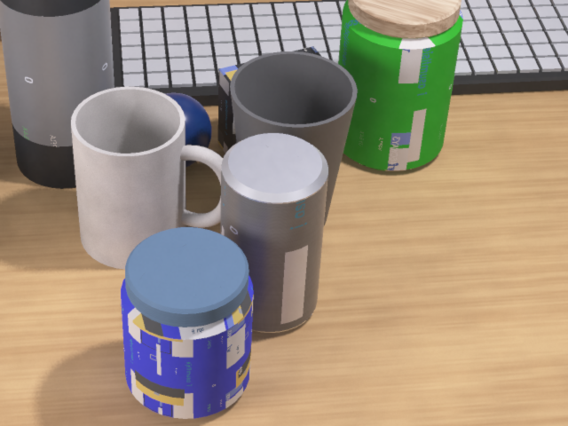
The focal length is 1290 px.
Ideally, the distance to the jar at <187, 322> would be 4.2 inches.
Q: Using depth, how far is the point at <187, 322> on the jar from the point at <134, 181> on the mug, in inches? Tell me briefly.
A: Approximately 5.4 inches.
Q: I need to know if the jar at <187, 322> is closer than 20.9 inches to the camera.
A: No.
